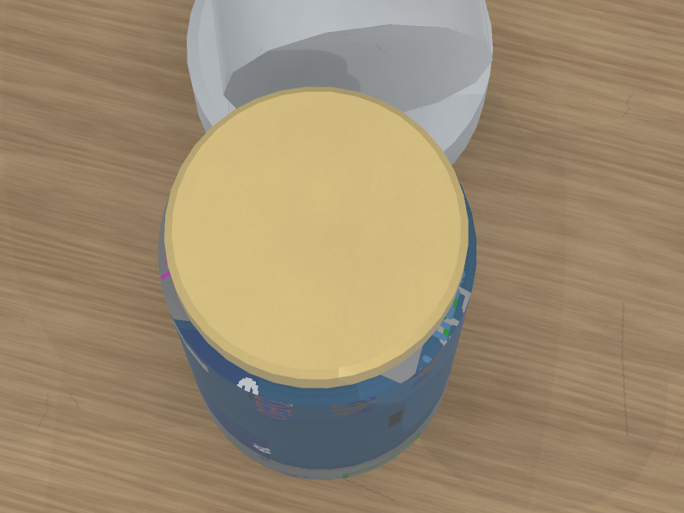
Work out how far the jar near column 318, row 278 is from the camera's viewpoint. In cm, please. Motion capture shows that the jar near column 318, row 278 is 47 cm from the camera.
It's 47 cm.
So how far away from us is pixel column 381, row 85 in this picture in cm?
The depth is 53.8 cm.
